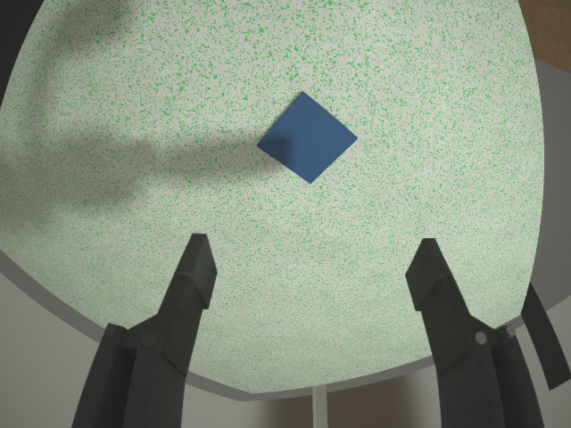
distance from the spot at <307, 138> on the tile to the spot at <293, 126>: 1.4cm
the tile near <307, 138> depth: 19.8cm
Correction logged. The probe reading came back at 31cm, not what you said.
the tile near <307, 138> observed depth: 31cm
